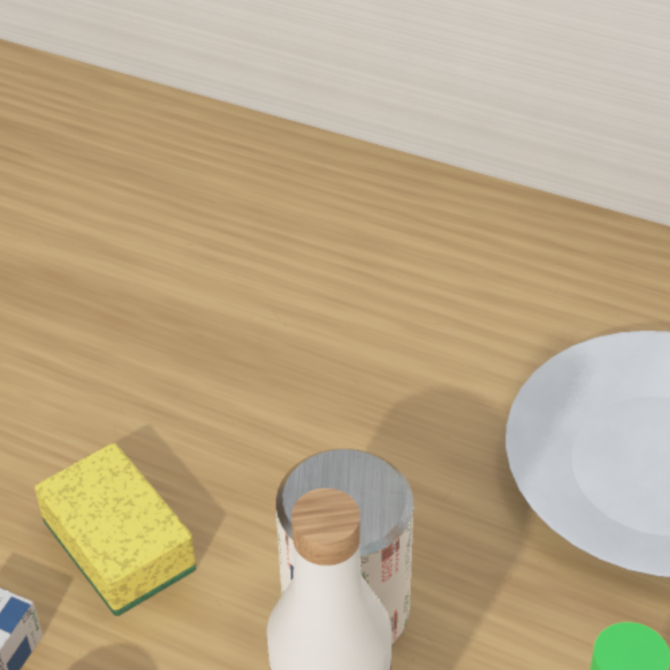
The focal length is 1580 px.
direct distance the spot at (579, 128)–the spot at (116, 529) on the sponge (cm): 44
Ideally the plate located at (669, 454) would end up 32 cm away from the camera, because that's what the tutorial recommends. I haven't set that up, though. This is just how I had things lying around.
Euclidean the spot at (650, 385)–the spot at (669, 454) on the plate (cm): 5
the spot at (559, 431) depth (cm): 101
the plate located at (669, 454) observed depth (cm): 100
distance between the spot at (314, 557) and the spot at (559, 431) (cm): 35
